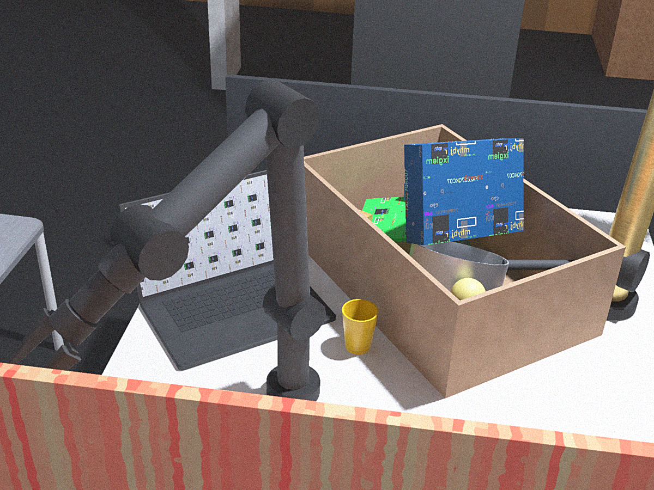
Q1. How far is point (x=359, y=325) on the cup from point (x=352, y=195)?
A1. 47.6cm.

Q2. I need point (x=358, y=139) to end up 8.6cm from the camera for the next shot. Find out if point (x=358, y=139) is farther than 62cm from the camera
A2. Yes.

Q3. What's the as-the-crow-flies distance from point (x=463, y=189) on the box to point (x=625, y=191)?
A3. 32.6cm.

